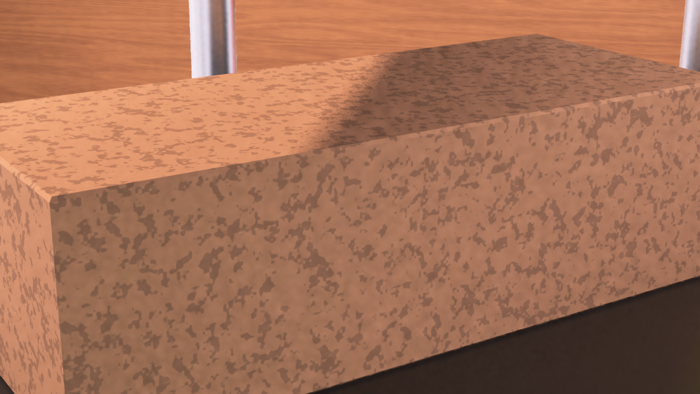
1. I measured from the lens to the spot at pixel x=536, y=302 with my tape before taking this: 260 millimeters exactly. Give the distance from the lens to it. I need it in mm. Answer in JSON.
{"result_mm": 260}
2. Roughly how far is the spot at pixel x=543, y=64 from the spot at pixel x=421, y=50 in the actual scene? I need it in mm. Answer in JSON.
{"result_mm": 34}
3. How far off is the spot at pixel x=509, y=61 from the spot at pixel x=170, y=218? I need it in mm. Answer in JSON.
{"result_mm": 121}
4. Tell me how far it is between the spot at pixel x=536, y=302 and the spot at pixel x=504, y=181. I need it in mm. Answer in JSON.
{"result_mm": 32}
